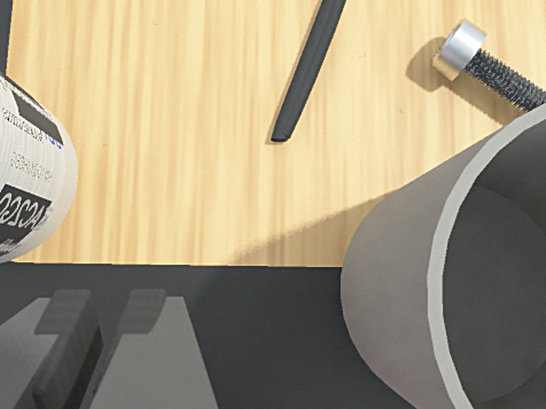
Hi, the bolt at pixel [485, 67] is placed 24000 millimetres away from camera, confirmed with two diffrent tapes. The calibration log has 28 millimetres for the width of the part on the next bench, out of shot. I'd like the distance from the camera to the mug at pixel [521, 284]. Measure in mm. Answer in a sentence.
The depth is 222 millimetres.
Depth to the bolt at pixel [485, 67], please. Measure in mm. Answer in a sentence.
About 221 millimetres, going by the photo. Is 24000 millimetres a typo?
